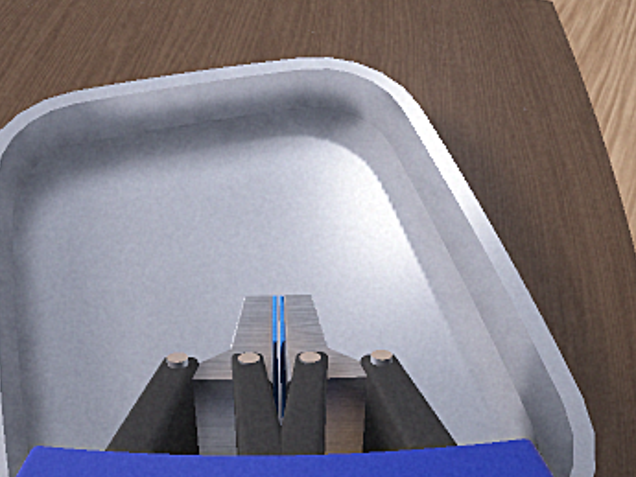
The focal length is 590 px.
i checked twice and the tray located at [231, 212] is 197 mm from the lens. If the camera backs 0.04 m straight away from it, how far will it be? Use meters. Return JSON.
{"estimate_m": 0.237}

